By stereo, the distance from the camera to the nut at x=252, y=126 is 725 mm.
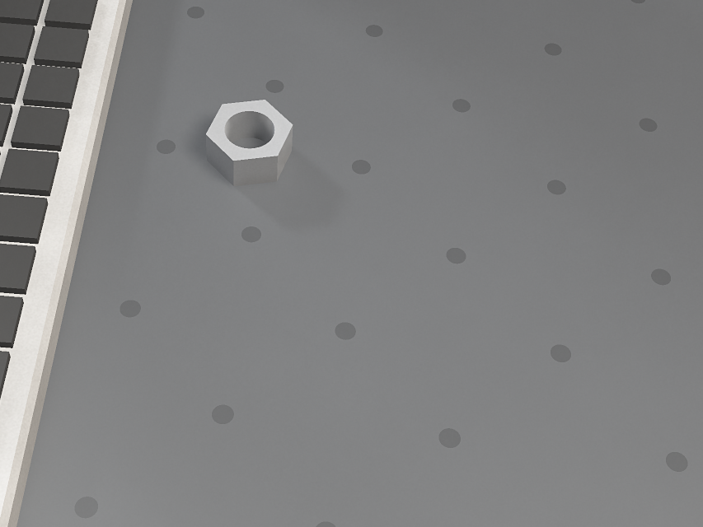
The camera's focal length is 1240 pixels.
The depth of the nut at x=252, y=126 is 725 mm.
